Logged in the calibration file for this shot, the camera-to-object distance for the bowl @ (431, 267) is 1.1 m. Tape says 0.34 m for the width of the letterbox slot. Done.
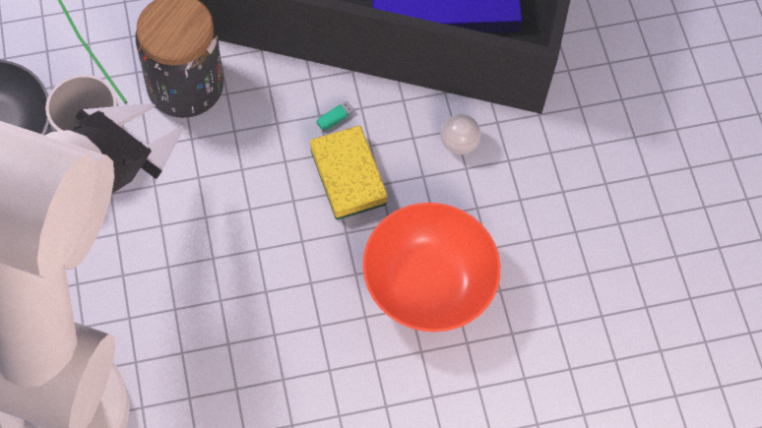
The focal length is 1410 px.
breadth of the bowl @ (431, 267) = 0.1 m
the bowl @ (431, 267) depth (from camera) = 1.1 m
